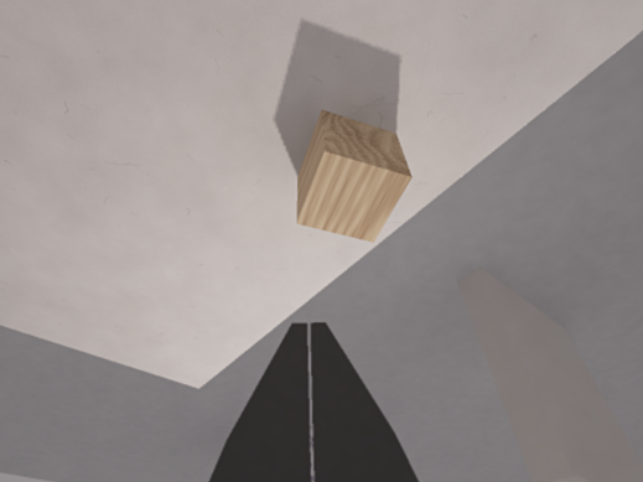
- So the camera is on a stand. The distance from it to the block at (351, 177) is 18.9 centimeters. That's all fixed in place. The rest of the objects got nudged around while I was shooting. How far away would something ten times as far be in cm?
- Going by the figure you gave, it's 189 cm.
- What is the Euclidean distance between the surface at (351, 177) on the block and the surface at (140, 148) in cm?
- I get 12.5 cm.
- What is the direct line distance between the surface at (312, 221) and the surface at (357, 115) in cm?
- It comes to 6.3 cm.
